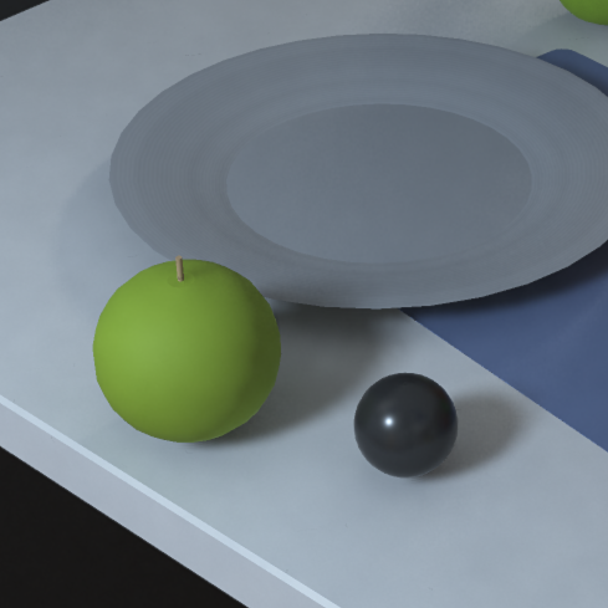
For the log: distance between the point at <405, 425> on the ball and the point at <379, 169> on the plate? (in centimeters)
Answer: 23.2cm or so.
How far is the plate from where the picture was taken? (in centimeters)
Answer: Roughly 84.9cm from the viewpoint.
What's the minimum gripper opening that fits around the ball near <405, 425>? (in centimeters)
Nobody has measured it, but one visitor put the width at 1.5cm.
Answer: It's about 3.9cm across.
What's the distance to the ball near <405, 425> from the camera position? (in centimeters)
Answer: Maybe 64cm.
